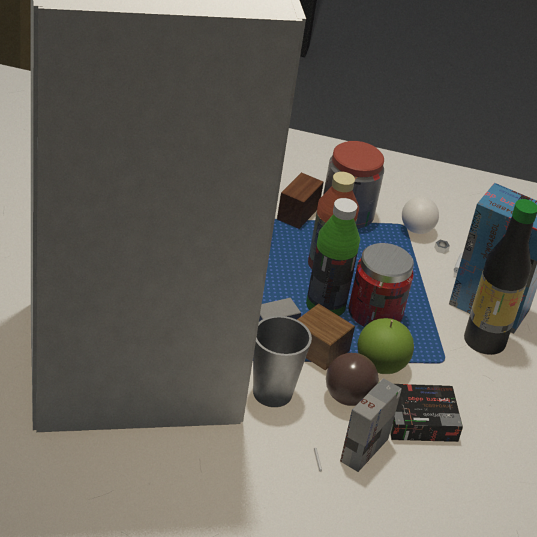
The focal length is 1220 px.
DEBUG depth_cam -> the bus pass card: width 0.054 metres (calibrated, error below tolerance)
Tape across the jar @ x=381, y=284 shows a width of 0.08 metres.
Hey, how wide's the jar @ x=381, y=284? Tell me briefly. 0.08 metres
